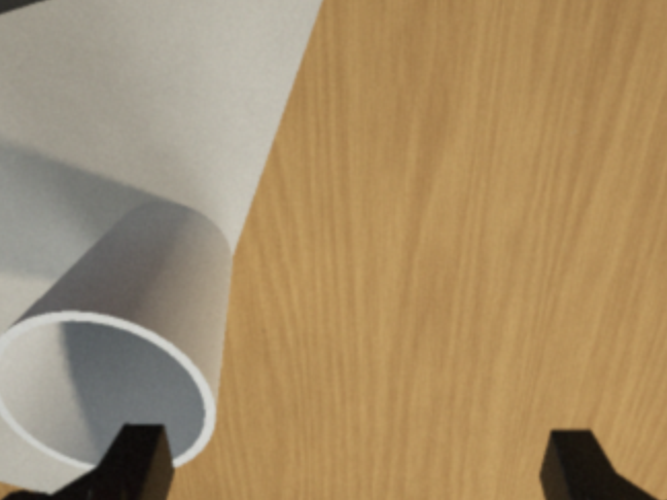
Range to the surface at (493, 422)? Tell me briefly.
Approximately 318 millimeters.
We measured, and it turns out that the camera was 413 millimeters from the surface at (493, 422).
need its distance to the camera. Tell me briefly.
413 millimeters from the camera.
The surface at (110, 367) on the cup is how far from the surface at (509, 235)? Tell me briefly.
It comes to 207 millimeters.
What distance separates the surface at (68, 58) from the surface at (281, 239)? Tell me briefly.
I get 126 millimeters.
